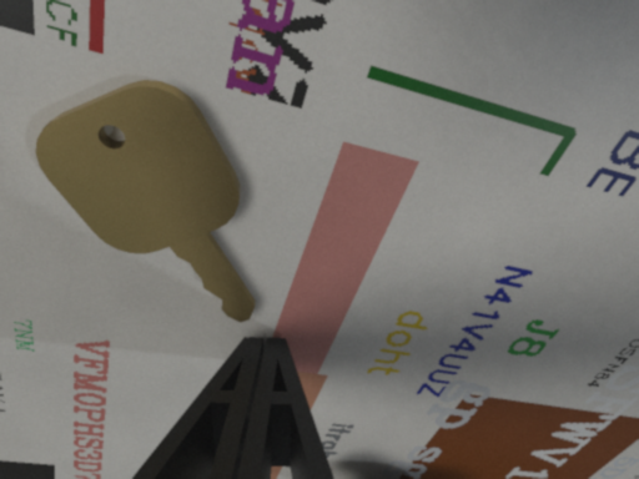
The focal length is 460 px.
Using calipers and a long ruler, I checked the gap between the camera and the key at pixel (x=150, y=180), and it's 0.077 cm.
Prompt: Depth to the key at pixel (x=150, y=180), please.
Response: 0.077 cm can't be right. It looks like about 0.077 m.

